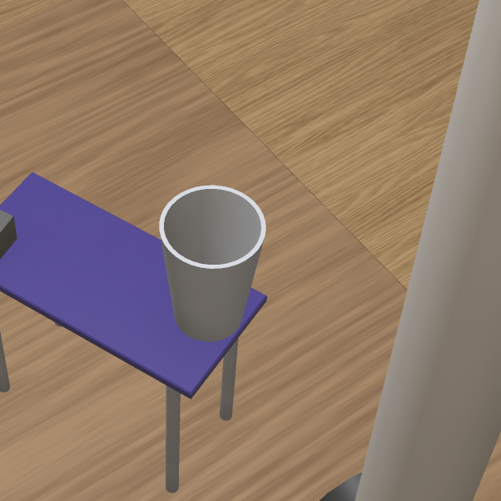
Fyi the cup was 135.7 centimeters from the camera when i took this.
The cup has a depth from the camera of 135.7 centimeters.
